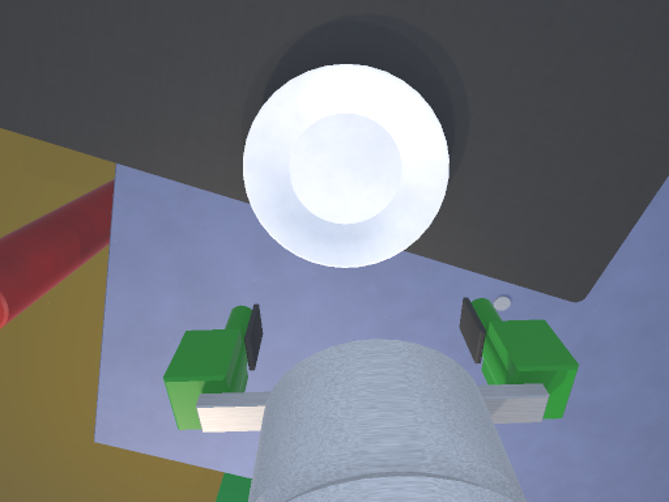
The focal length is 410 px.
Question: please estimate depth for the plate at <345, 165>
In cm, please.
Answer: 40.9 cm

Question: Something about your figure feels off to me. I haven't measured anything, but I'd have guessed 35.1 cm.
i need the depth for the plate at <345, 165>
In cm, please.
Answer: 40.9 cm

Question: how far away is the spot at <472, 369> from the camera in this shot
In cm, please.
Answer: 51.8 cm

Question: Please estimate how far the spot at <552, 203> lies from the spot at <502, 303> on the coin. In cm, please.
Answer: 12.5 cm

